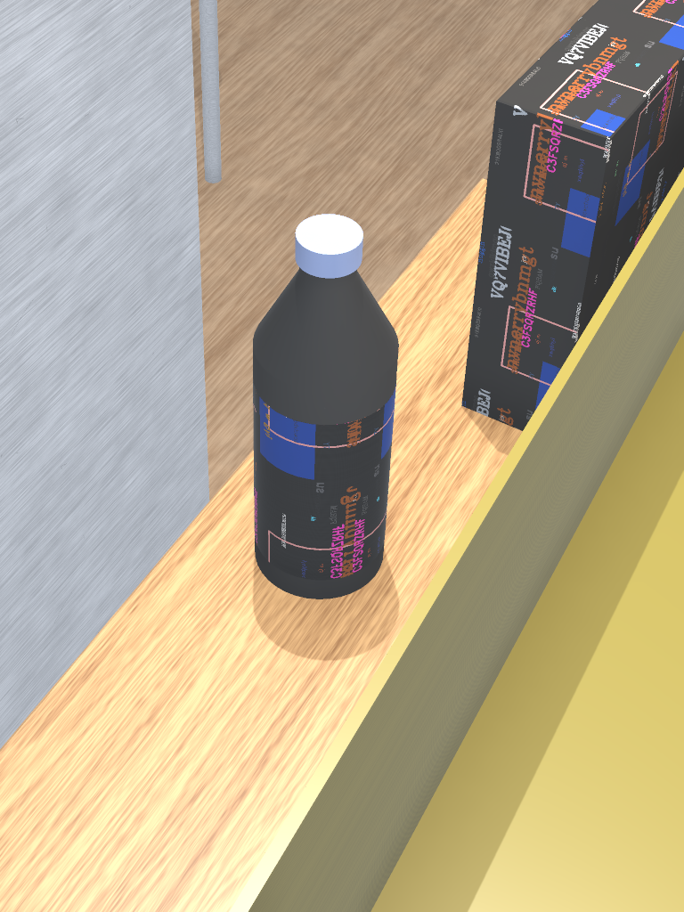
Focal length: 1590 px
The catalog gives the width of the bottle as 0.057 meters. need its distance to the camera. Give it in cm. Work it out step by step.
True size = 5.7 cm, as given
Endpoints: (253, 406), (394, 406)
Size in pixels = 394 − 253 = 141 px
Depth = focal length × true size / size in pixels = 1590 × 5.7 / 141 = 64.3 cm
